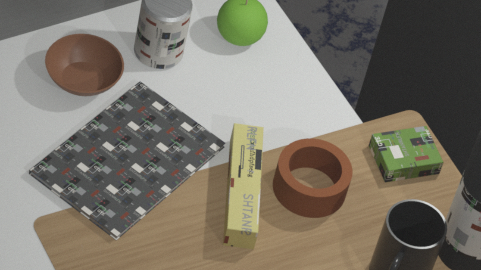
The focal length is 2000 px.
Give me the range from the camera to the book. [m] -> The depth of the book is 2.82 meters.
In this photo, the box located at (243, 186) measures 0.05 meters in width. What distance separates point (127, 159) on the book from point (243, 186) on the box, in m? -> Measured point to point, point (127, 159) on the book and point (243, 186) on the box are 0.19 meters apart.
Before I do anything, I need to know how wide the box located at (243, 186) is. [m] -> In reality, the box located at (243, 186) is 0.05 meters wide.
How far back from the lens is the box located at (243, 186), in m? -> The distance between the lens and the box located at (243, 186) is 2.99 meters.
